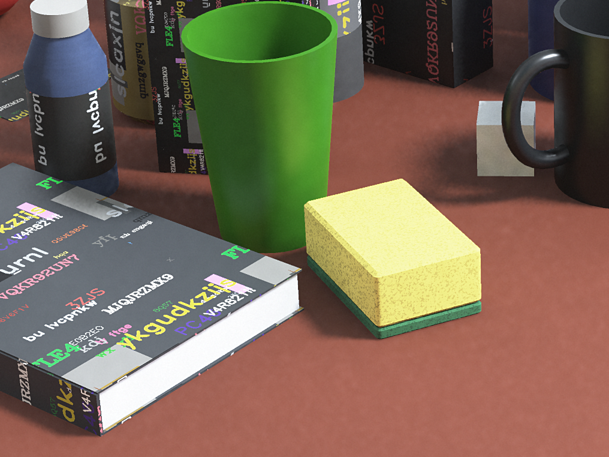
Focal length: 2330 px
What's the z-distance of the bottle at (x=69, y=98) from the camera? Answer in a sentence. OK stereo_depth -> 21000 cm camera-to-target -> It looks closer to 123.1 cm, so I'd double-check that 21000 cm.
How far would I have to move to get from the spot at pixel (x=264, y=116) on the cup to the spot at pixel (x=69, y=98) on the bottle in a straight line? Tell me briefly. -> ~12.9 cm
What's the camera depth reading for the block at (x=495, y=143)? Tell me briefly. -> Somewhere near 125.6 cm.
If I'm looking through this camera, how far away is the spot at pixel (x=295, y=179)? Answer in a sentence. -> Its depth is about 118 cm.
